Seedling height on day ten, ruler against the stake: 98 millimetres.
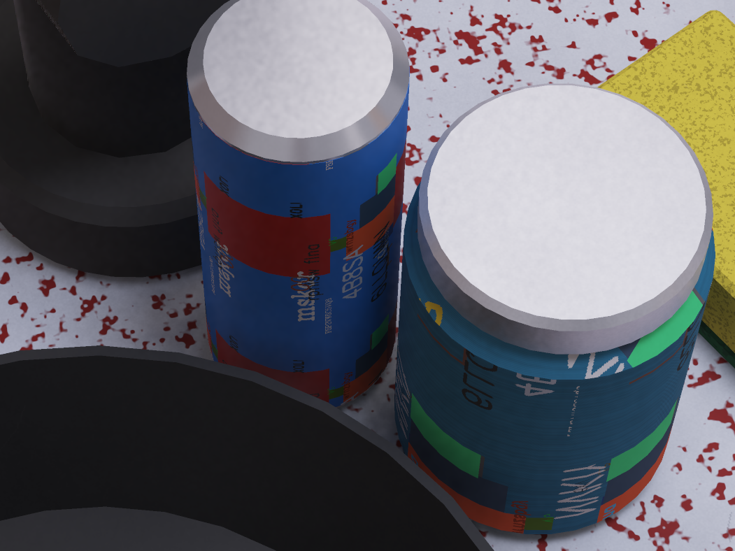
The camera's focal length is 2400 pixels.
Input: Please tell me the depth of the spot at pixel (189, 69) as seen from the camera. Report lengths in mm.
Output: Approximately 570 millimetres
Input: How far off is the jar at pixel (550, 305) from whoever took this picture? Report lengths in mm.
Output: Approximately 559 millimetres
